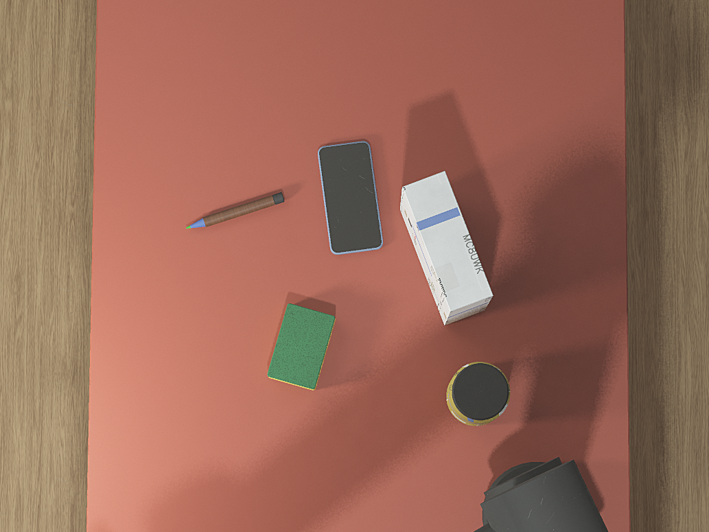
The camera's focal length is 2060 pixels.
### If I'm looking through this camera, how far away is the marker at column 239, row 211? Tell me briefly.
The camera is 2.72 metres from the marker at column 239, row 211.

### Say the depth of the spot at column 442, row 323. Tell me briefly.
That's 2.72 metres.

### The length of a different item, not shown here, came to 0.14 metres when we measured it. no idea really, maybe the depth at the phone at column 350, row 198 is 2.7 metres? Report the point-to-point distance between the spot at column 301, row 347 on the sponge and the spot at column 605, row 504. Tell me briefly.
approx 0.45 metres

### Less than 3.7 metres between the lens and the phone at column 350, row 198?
Yes

